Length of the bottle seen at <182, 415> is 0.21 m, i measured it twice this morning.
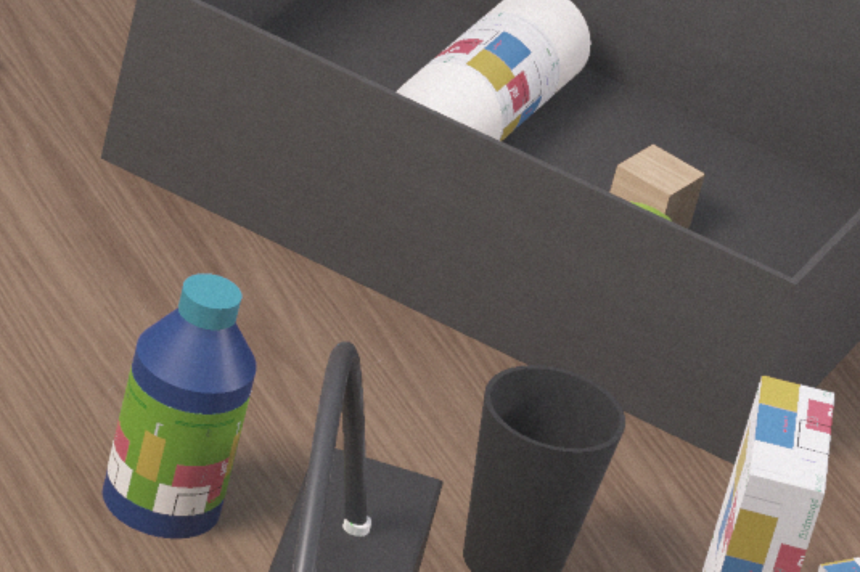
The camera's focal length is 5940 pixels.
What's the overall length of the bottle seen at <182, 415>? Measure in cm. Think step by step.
Physical size ≈ 21.0 cm, as given
No estimate is needed, so the answer is 21.0 cm.
